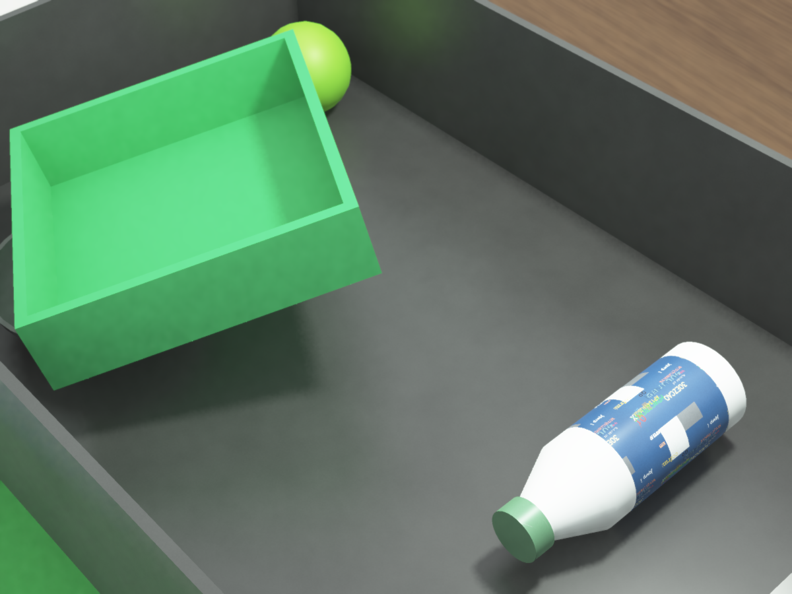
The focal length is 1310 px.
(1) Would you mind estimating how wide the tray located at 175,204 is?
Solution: 185 mm.
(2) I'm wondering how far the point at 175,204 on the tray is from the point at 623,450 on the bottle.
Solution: 310 mm.
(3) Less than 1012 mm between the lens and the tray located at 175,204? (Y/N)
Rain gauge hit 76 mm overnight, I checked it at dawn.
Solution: Y.
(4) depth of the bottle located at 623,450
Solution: 649 mm.
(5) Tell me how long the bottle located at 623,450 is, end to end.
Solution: 156 mm.
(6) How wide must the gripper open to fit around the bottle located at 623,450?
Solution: 51 mm.
